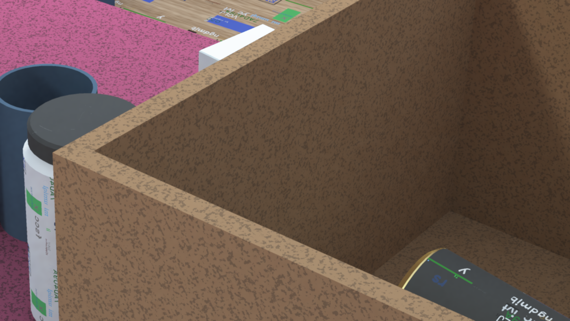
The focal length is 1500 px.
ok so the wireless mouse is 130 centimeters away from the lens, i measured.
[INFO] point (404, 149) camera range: 98.5 centimeters.
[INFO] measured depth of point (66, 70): 103.4 centimeters.
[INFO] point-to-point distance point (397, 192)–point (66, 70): 24.3 centimeters.
